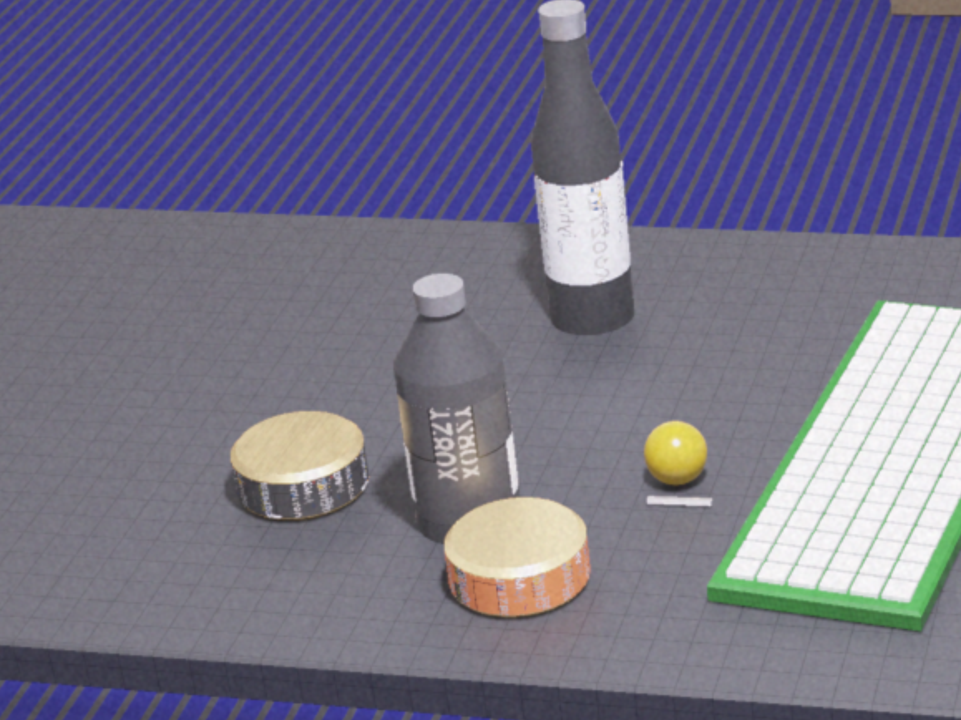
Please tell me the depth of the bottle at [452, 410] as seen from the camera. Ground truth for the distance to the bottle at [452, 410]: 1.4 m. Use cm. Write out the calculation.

Distance = 140.0 cm, as given
Answer: 140.0 cm
